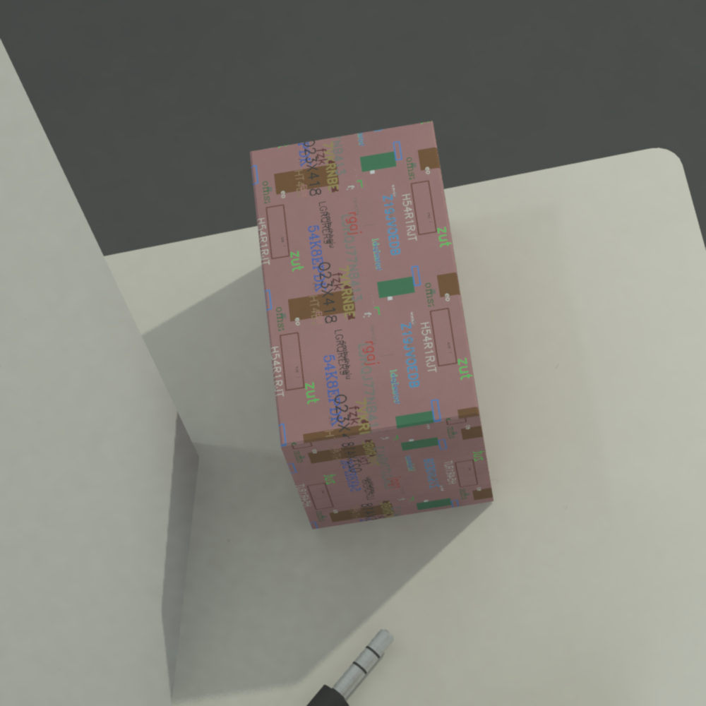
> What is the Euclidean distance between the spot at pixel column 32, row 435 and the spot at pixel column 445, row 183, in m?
about 1.347 meters
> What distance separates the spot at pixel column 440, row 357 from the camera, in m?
about 0.7 meters
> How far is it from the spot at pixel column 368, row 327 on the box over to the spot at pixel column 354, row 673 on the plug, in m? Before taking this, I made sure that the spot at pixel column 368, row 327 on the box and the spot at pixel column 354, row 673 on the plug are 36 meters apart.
It looks closer to 0.126 meters, so I'd double-check that 36 meters.
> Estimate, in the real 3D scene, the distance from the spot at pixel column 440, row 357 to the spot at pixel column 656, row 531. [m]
about 0.113 meters
